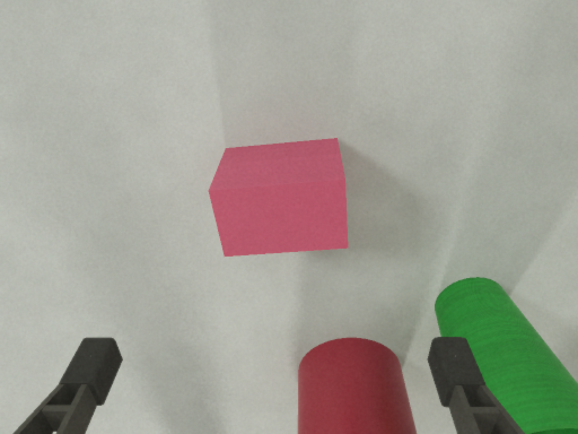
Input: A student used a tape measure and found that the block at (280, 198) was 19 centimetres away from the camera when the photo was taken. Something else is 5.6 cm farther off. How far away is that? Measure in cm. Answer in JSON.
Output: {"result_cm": 24.6}
